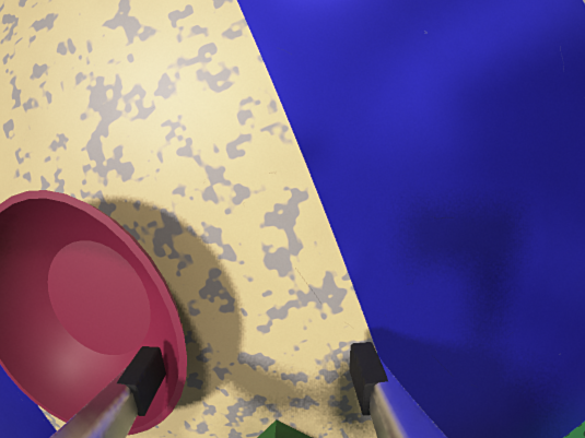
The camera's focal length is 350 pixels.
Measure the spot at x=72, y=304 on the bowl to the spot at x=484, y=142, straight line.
8in

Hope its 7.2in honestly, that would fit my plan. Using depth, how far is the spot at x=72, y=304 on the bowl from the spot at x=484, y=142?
8in

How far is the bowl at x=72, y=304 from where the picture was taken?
5.8in

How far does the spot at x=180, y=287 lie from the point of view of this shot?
5.8in

